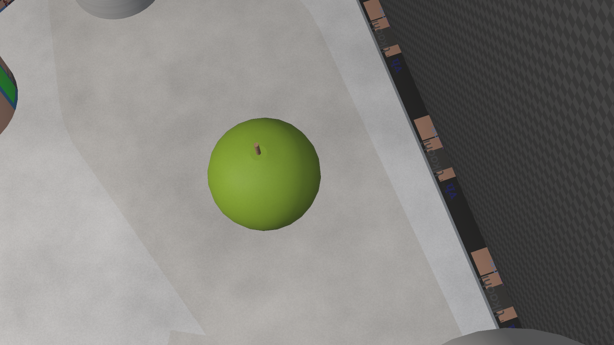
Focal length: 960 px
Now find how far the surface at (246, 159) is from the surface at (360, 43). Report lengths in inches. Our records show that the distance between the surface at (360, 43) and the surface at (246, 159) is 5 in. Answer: 5
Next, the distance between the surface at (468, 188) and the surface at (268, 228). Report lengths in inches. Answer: 32.4
